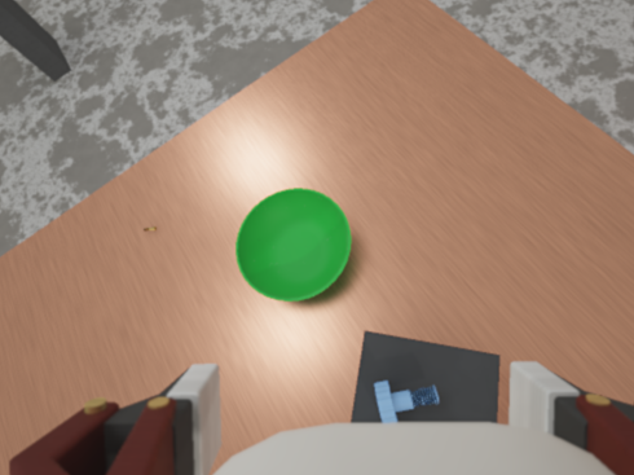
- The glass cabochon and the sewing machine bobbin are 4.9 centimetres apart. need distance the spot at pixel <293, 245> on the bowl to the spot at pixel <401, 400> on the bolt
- 22.8 centimetres
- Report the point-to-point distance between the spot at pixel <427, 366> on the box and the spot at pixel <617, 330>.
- 20.7 centimetres
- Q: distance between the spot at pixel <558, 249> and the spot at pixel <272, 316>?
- 34.2 centimetres
